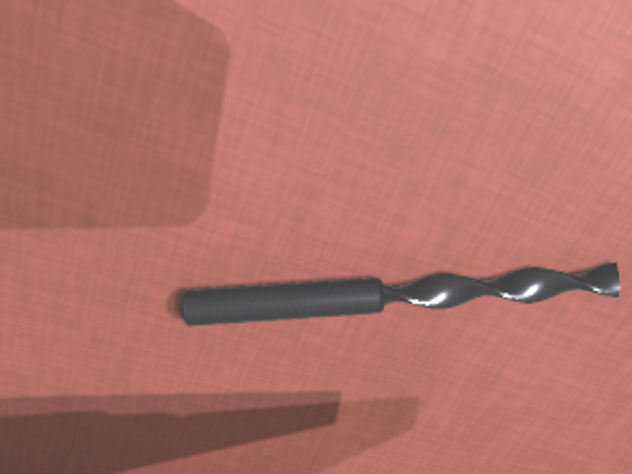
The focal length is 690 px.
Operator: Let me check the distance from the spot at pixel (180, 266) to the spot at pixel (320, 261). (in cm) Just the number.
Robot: 2.9
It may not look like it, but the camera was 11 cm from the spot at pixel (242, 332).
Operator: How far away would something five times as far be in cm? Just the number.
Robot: 55
